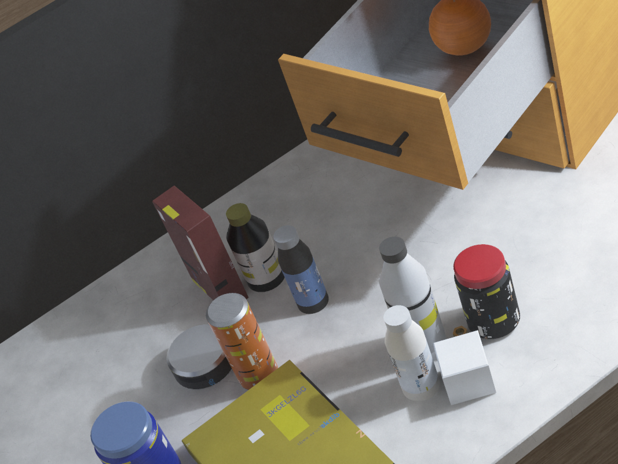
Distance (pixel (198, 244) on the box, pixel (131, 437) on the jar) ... 0.28 m
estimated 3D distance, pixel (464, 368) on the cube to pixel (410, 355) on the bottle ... 0.06 m
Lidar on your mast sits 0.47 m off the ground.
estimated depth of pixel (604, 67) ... 1.64 m
